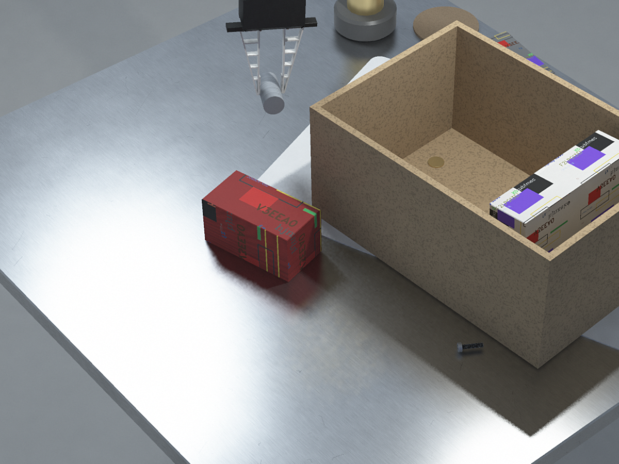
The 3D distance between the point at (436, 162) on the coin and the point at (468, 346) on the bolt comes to 1.1 ft.
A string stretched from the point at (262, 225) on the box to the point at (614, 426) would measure 3.2 ft.
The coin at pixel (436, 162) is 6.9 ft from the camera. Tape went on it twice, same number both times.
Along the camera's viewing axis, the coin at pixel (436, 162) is 6.9 ft out.
